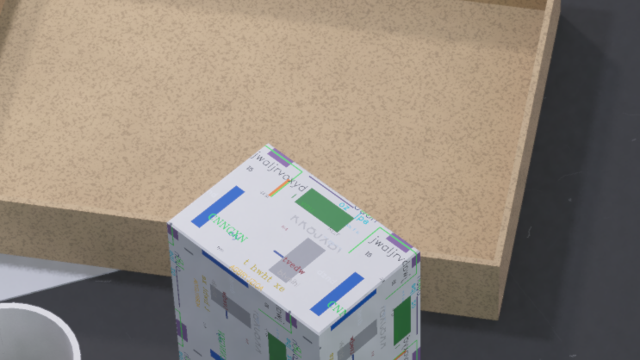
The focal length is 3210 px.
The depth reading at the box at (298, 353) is 1.38 meters.
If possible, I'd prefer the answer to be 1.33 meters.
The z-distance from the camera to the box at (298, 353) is 1.38 meters.
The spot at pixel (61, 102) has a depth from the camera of 1.69 meters.
